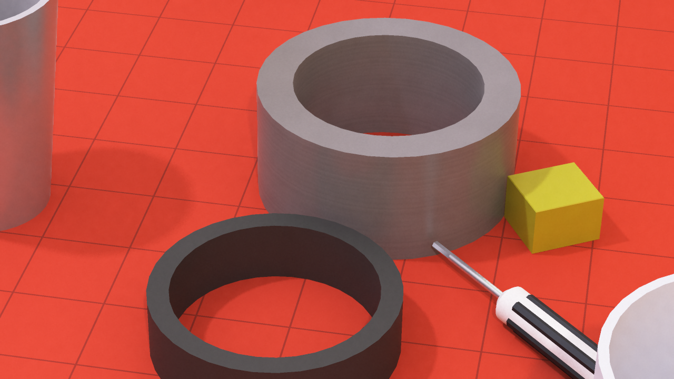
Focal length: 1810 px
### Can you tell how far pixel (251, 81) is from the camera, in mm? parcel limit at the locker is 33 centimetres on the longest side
806 millimeters

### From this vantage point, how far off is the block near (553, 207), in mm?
695 millimeters

